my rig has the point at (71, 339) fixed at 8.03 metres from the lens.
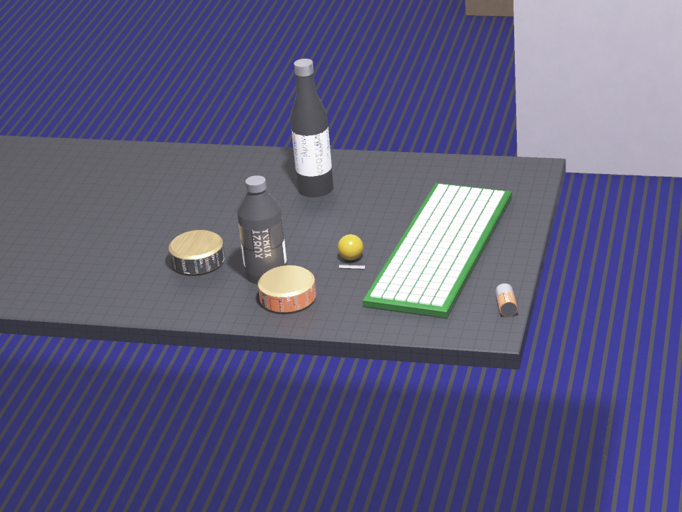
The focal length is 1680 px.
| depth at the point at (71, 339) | 8.03 metres. |
